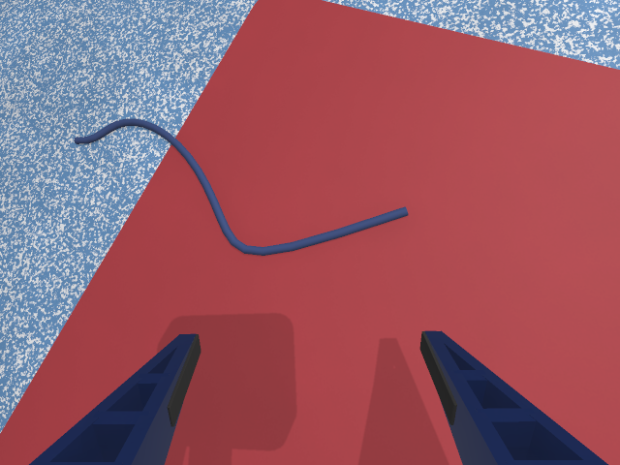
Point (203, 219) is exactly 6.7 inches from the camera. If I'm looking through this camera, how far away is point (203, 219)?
6.7 inches
